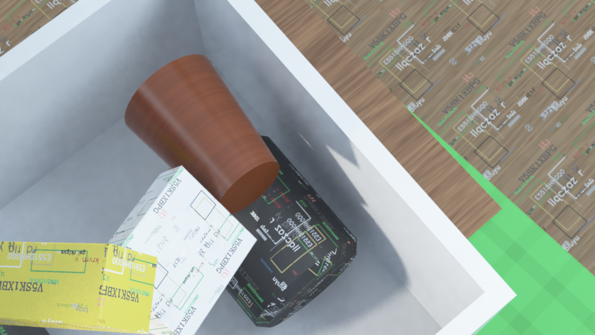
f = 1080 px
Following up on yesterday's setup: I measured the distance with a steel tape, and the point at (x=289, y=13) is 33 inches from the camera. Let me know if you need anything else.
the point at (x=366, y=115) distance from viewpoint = 32 inches
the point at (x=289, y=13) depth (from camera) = 33 inches
